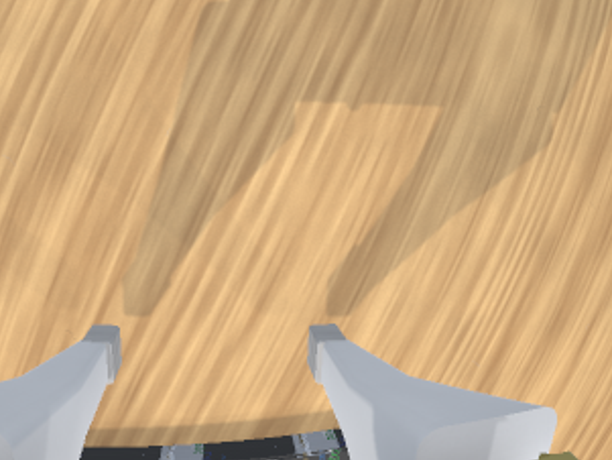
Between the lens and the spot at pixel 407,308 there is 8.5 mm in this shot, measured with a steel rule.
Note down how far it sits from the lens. About 192 mm, going by the photo. Is 8.5 mm a typo?
